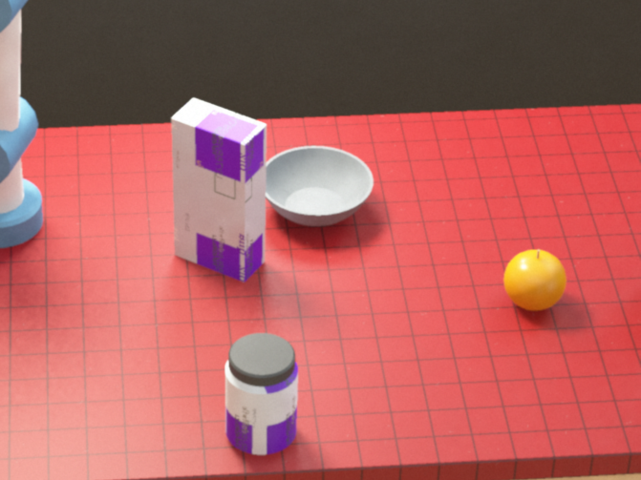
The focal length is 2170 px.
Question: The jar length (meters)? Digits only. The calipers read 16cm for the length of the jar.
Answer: 0.16

